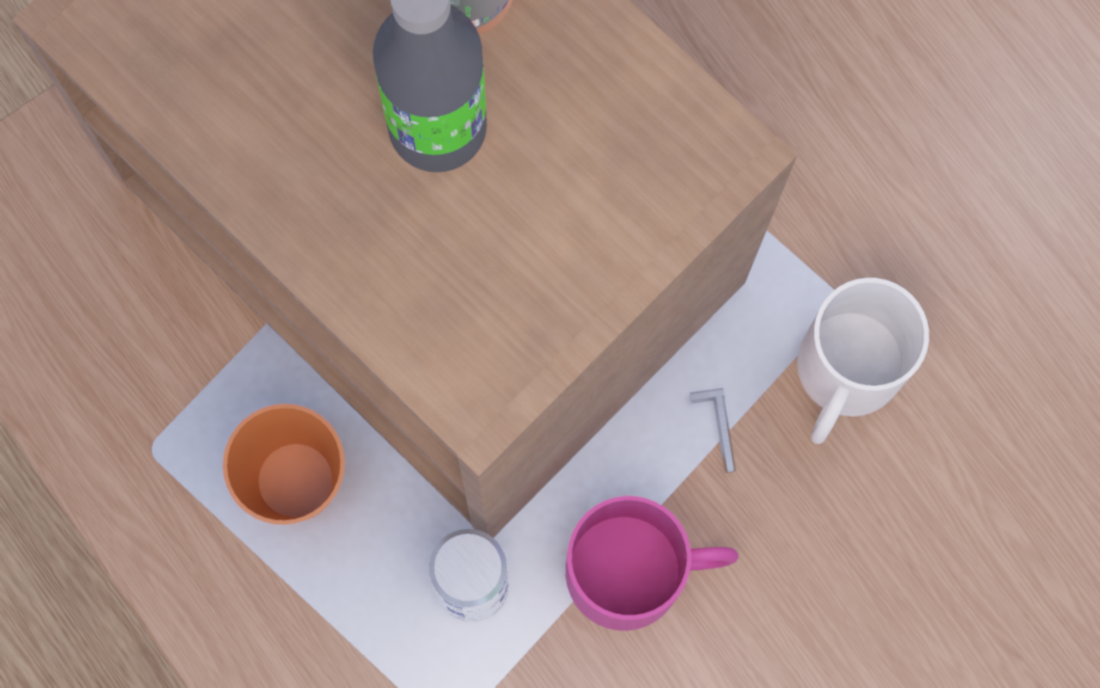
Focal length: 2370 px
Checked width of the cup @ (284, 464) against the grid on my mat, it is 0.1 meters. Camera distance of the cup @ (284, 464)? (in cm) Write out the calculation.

True size = 10.0 cm (as stated)
Edge pixels: (223, 464), (344, 464)
Apparent size = 344 - 223 = 121 px
Depth = focal length * true size / apparent size = 2370 * 10.0 / 121 = 195.9 cm
